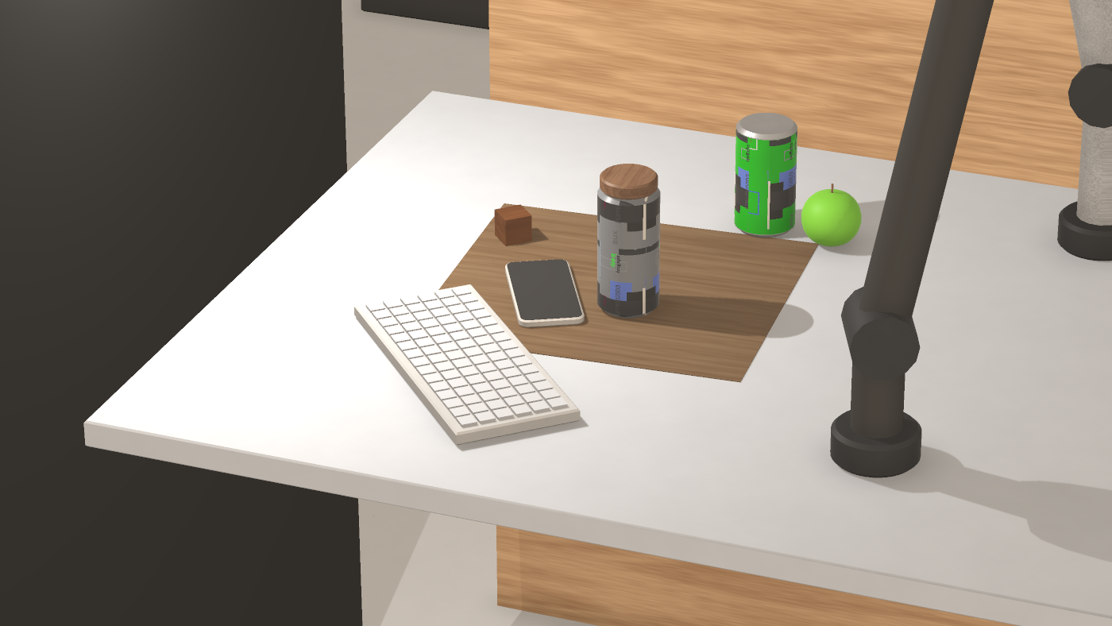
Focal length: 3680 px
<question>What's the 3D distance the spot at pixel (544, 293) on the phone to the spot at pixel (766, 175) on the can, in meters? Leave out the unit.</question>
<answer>0.29</answer>
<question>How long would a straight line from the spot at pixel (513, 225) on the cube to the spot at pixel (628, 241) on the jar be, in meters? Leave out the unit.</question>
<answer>0.23</answer>
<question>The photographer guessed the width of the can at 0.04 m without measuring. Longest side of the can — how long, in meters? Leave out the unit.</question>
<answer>0.13</answer>
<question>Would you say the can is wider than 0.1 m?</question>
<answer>no</answer>
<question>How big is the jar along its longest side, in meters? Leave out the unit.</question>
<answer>0.16</answer>
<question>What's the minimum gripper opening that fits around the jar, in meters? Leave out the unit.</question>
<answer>0.06</answer>
